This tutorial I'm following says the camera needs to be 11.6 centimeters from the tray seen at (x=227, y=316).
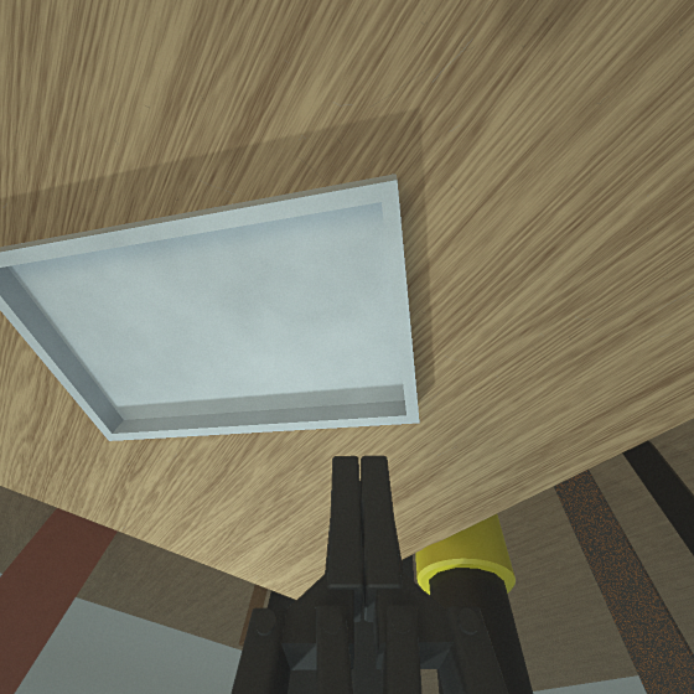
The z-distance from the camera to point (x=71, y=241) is 16.6 centimeters.
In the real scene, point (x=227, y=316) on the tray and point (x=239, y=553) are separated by 30.4 centimeters, point to point.
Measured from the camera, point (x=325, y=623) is 7.6 centimeters away.
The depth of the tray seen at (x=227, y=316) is 19.8 centimeters.
